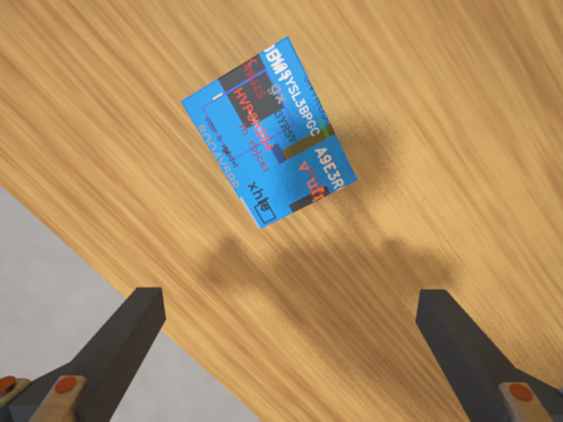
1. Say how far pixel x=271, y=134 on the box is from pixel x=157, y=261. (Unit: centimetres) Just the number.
13.4
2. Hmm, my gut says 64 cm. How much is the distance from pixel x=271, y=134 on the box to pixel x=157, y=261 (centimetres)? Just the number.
13.4
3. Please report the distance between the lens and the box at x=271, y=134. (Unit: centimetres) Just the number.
16.1
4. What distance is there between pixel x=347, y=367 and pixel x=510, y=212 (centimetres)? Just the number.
16.2
